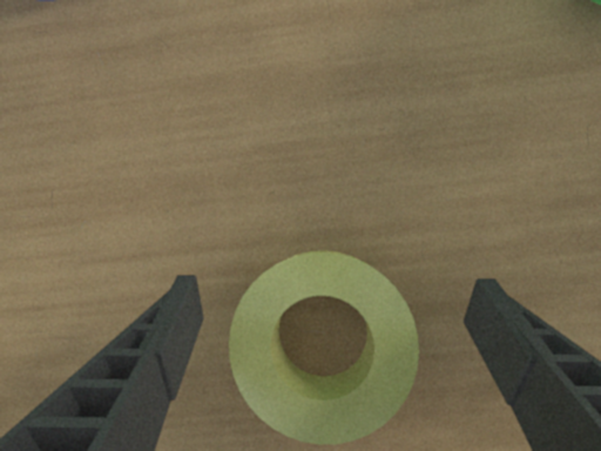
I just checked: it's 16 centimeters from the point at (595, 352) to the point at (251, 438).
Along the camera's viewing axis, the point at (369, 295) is 13.9 centimeters out.
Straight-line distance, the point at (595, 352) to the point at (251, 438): 16 centimeters.
